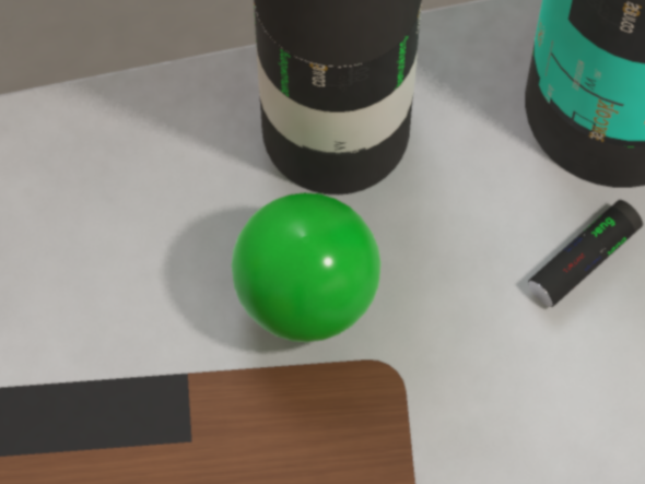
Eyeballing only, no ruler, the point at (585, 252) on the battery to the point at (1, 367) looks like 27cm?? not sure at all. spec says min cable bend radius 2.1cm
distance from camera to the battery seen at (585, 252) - 86cm
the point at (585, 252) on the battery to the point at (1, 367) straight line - 23cm
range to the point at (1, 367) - 85.8cm
